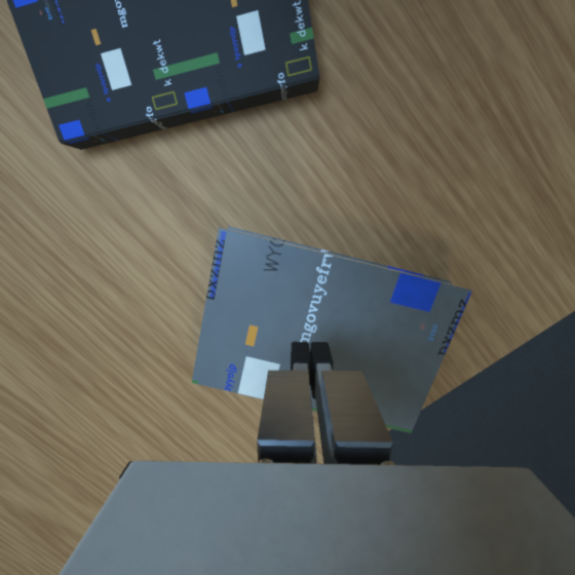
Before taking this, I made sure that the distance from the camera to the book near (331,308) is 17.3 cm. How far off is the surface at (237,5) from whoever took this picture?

14.2 cm.

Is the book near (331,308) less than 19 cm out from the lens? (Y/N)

Y.

